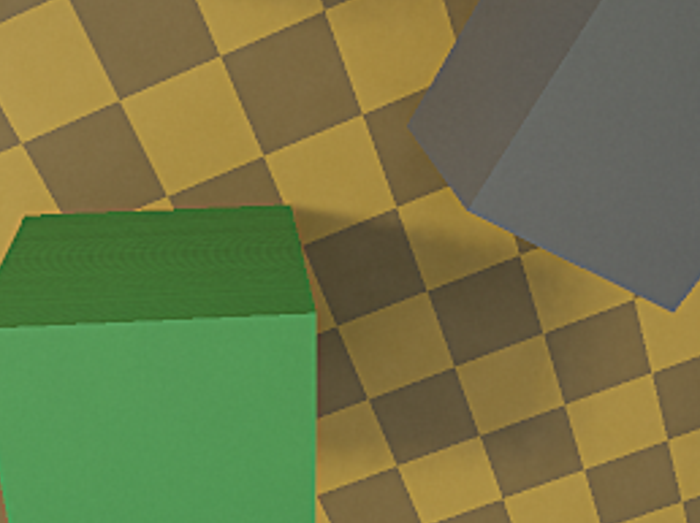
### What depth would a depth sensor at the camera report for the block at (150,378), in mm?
154 mm from the camera.

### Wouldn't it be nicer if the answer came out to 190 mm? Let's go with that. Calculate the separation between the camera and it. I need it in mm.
Close to 154 mm.

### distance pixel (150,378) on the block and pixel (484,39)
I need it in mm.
About 89 mm.

